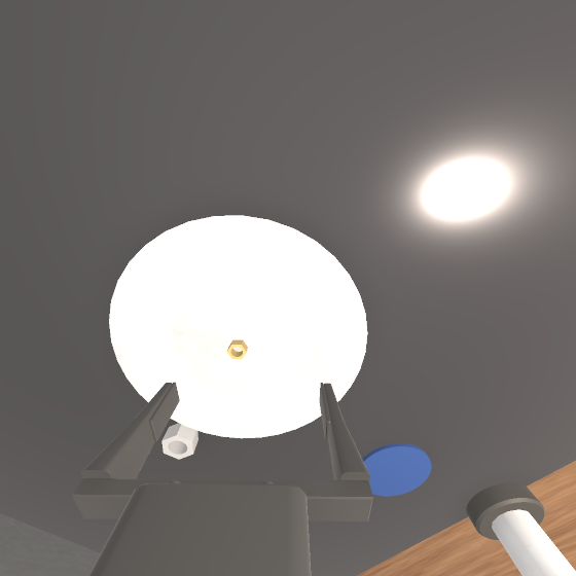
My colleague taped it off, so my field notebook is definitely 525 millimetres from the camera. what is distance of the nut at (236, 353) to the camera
227 millimetres.
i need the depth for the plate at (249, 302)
213 millimetres.
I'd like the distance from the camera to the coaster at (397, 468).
294 millimetres.
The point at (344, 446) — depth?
100 millimetres.
